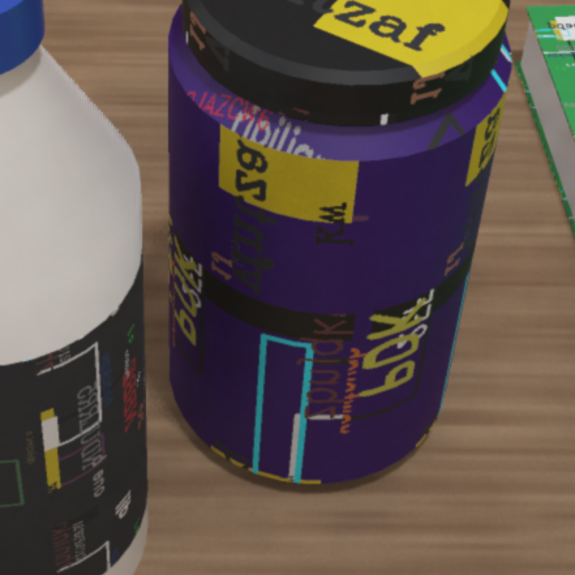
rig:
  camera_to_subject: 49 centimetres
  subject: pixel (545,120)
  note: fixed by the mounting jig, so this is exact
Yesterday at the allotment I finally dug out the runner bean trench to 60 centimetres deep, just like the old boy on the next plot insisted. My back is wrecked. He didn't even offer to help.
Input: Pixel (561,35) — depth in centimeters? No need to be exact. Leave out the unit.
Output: 49
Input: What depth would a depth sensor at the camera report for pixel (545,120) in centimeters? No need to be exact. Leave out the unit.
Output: 49
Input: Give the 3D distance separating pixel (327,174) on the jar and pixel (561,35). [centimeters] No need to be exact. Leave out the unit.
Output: 21
